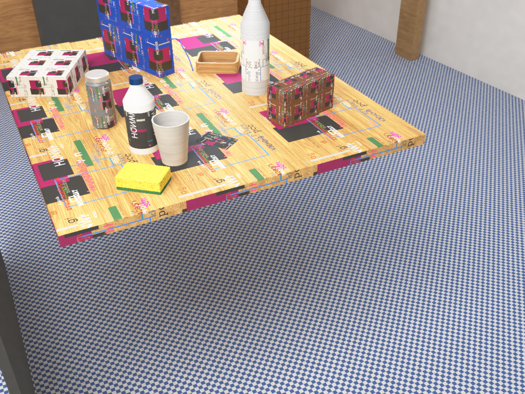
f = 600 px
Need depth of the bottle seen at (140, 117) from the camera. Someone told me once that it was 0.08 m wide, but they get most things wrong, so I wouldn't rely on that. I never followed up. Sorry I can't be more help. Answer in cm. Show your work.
Real size ≈ 6.7 cm
Edge pixels: (125, 116), (155, 112)
Apparent size = √((155 − 125)² + (116 − 112)²) = 30 px
Distance = focal length × real size ÷ apparent size = 600 × 6.7 ÷ 30 = 134.0 cm
